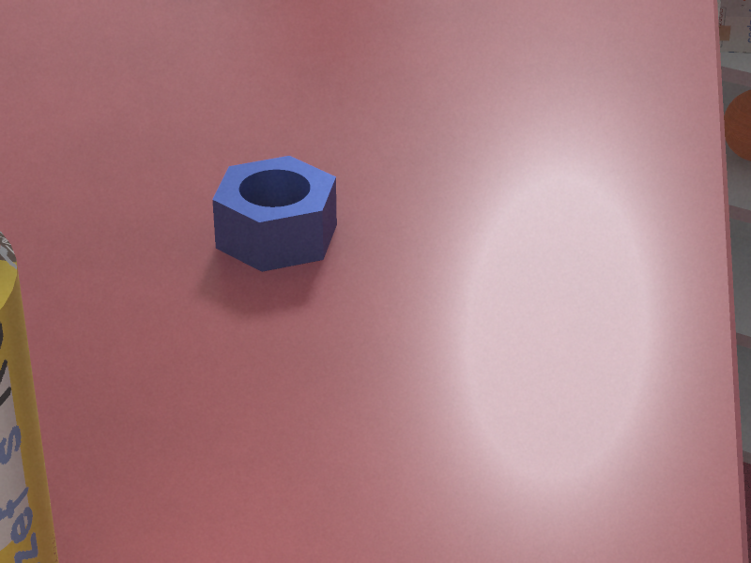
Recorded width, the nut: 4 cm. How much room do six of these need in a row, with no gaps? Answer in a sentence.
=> That would be 24 cm.
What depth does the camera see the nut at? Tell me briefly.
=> 58 cm.
